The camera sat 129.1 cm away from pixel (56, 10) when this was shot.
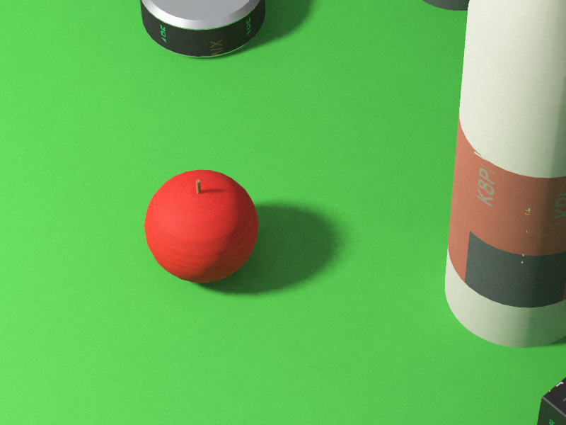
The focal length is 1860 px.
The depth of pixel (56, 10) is 129.1 cm.
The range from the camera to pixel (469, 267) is 107.1 cm.
